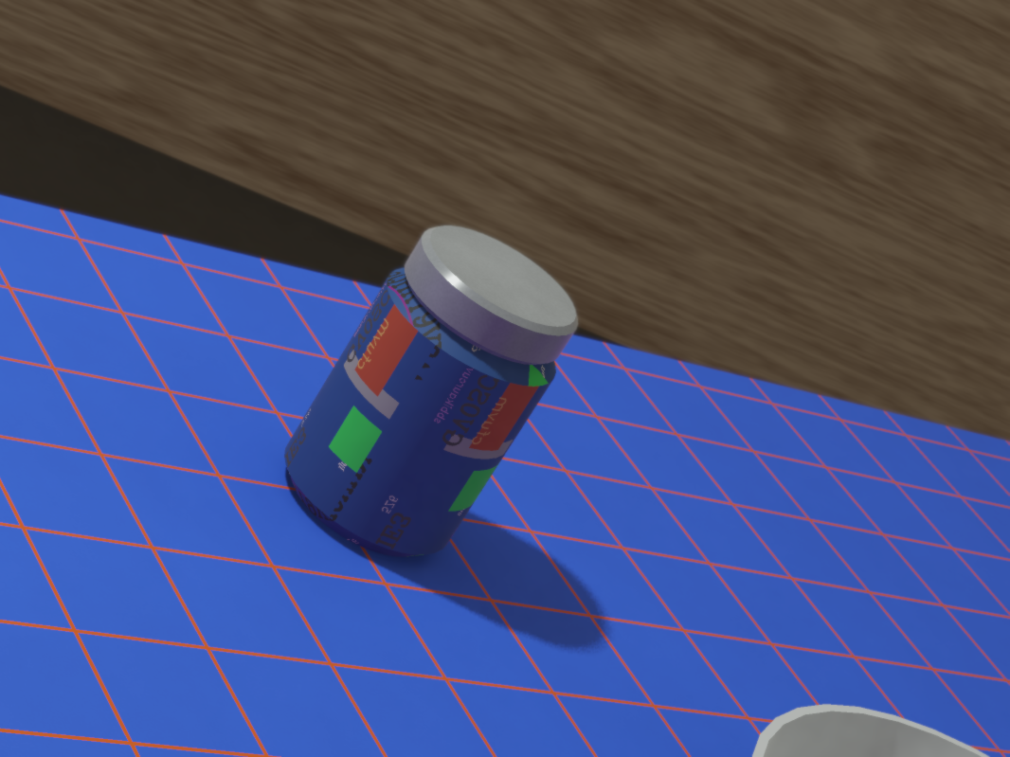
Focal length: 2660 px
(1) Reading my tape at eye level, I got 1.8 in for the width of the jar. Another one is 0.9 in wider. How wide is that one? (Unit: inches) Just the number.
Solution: 2.7
